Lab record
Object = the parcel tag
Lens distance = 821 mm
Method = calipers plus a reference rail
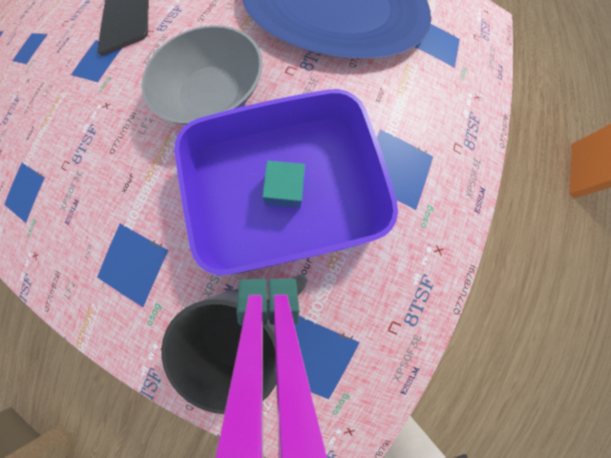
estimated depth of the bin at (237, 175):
273 mm
